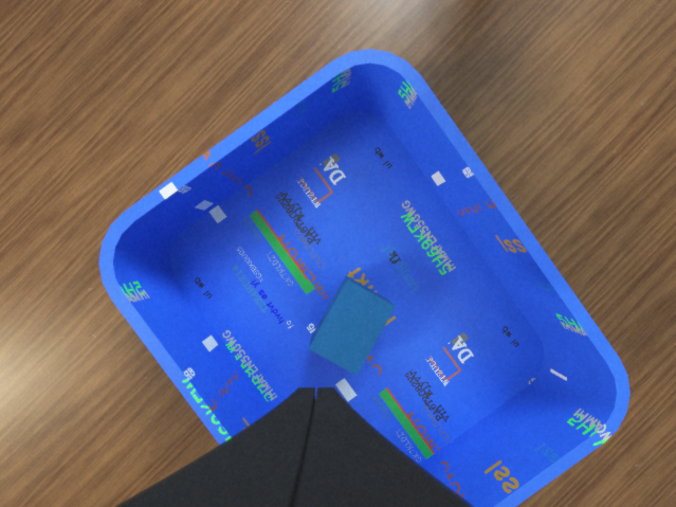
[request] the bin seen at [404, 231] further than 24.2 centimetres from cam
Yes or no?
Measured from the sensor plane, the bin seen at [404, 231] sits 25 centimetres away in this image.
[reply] Yes
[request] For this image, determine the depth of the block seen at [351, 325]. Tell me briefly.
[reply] The depth is 21.8 centimetres.
